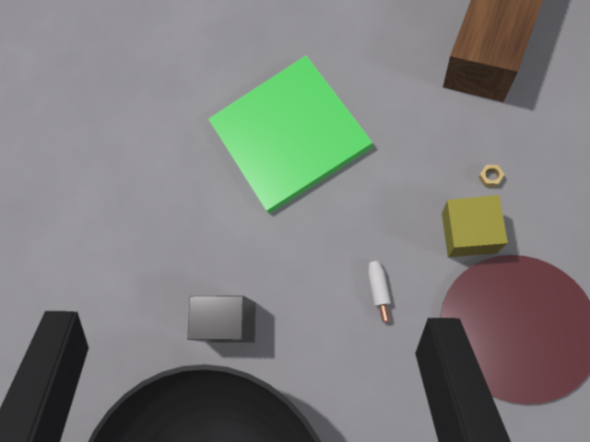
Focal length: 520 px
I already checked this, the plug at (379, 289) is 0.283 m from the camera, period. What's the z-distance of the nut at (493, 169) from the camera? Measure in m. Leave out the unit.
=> 0.297
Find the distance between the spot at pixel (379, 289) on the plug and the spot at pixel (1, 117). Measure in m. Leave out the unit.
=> 0.29
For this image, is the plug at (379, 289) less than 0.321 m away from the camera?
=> Yes
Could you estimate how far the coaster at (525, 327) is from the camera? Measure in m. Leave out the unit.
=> 0.273
